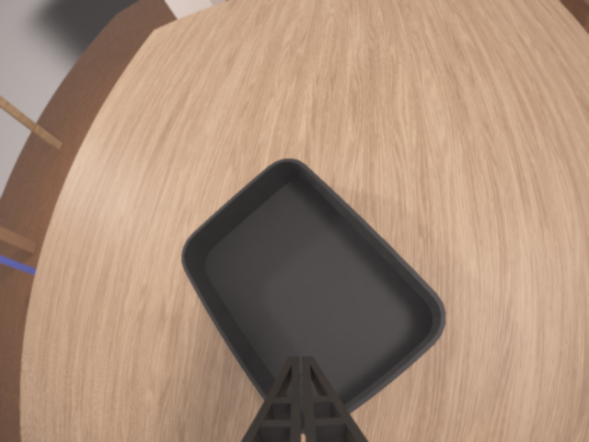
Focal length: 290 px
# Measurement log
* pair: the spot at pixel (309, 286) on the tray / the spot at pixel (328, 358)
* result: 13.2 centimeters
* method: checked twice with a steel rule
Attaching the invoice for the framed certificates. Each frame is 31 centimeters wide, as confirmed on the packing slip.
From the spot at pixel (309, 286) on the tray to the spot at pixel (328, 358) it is 13.2 centimeters.
